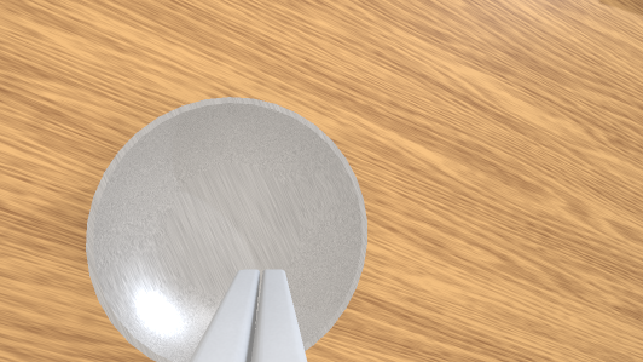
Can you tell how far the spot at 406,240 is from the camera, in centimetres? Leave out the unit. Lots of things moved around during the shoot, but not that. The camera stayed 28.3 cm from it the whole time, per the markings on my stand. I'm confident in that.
28.3
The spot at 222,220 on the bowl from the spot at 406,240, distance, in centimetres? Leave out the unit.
13.8
